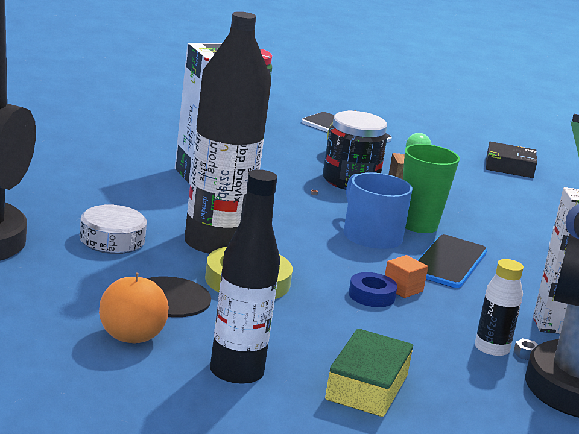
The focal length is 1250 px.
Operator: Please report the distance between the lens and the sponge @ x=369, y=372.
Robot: ~4.3 feet.
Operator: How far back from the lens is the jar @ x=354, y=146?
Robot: ~6.2 feet.
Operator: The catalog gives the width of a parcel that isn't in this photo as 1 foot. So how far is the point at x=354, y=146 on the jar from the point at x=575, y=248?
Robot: ~2 feet.
